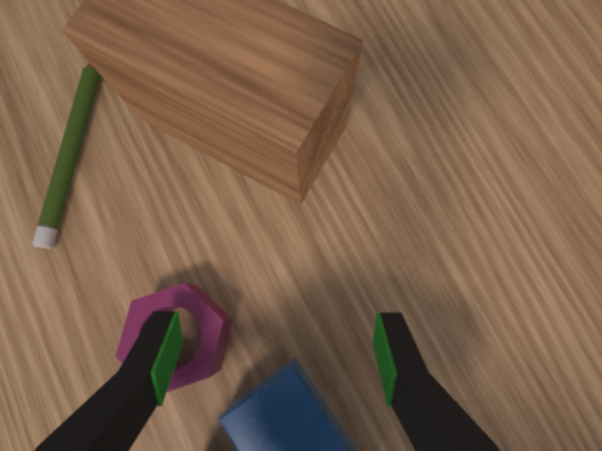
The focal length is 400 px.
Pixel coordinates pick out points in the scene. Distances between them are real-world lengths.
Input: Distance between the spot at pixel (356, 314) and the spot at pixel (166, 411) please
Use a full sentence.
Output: As the crow flies, the spot at pixel (356, 314) to the spot at pixel (166, 411) is 9.2 cm.
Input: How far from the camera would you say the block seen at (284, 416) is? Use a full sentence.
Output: Measured from the camera, the block seen at (284, 416) is 14.7 cm away.
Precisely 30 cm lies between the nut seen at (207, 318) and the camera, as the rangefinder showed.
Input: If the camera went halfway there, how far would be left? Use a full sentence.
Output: That comes to 15 cm.
